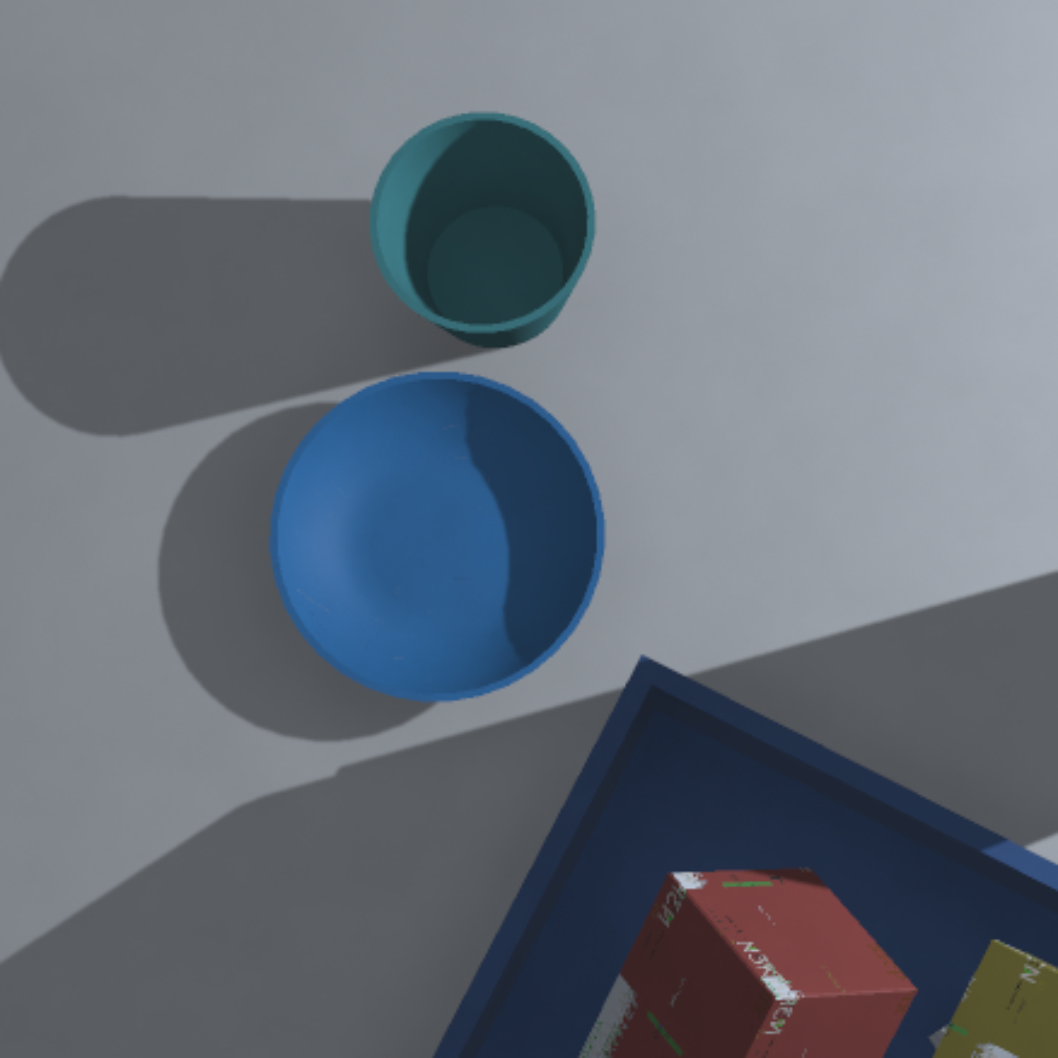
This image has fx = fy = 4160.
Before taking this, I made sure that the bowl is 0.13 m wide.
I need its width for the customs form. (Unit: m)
0.13 m, as you mentioned.

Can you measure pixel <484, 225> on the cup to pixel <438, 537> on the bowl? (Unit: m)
It comes to 0.13 m.

